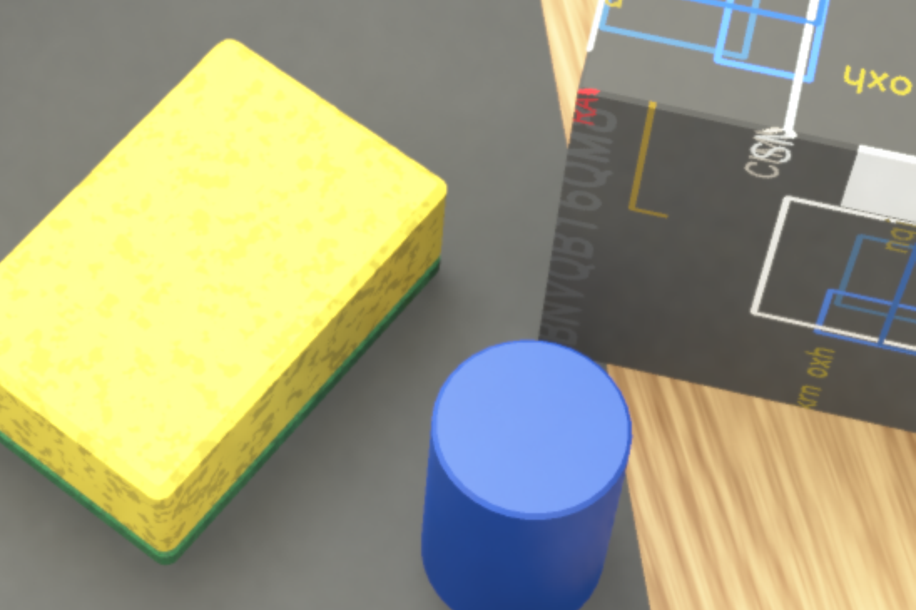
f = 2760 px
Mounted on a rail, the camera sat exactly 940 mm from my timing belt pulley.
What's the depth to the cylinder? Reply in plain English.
Along the camera's viewing axis, the cylinder is 509 mm out.
